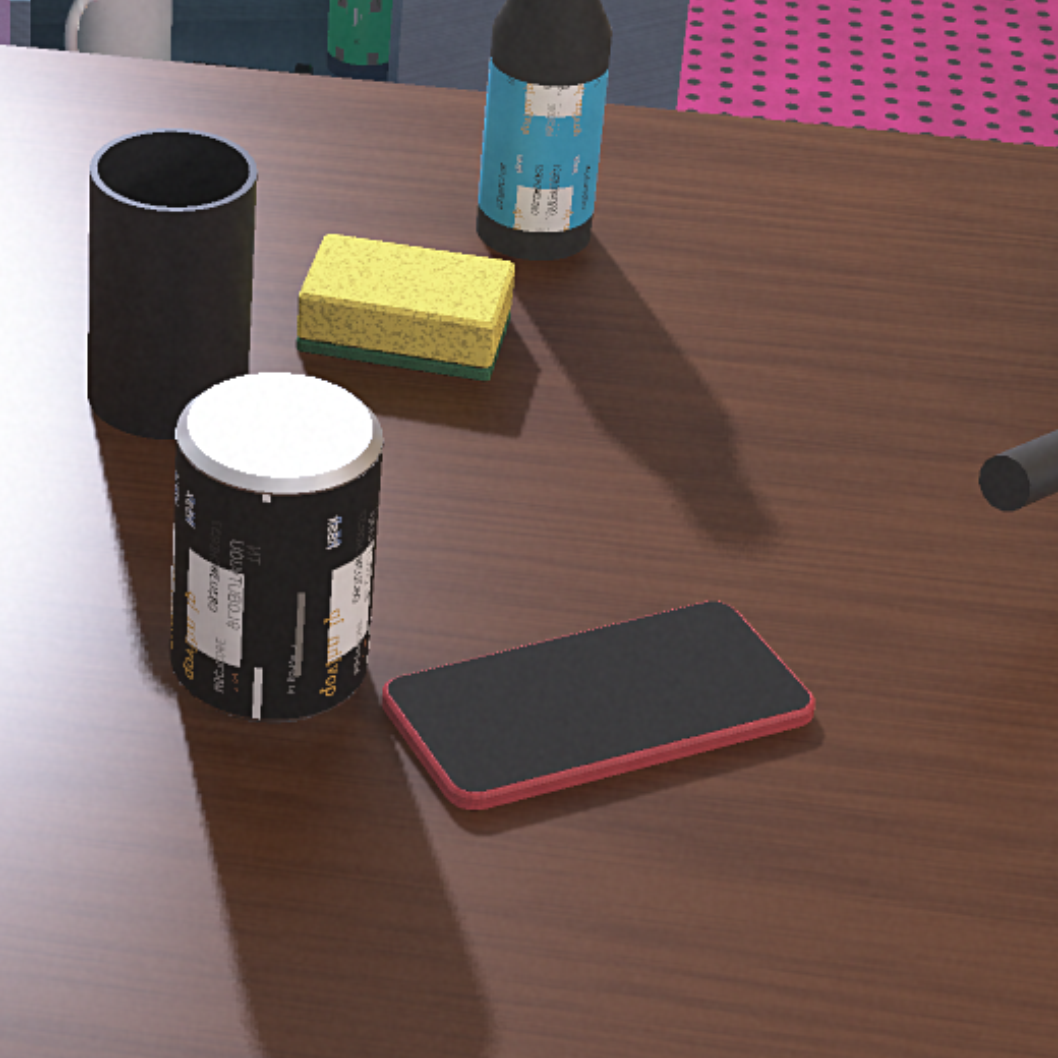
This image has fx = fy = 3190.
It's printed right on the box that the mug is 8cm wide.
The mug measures 8cm across.
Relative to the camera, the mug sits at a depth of 157cm.
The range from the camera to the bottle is 172cm.
